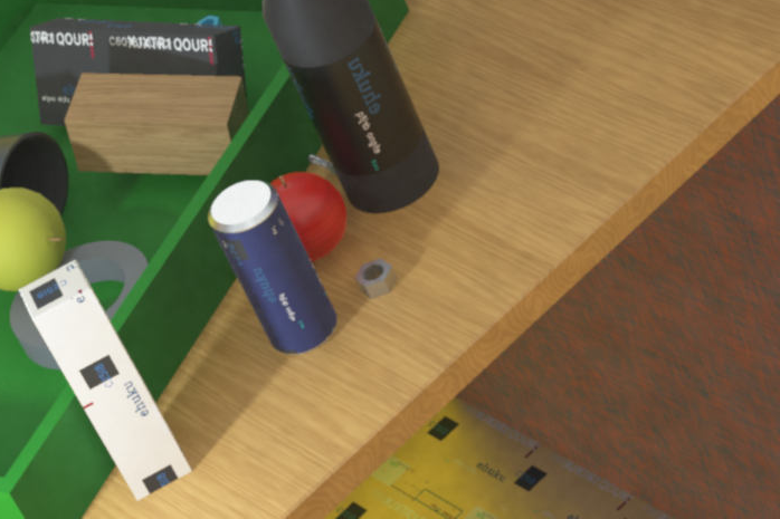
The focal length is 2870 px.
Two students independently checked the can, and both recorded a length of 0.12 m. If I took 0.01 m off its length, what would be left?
0.11 m.
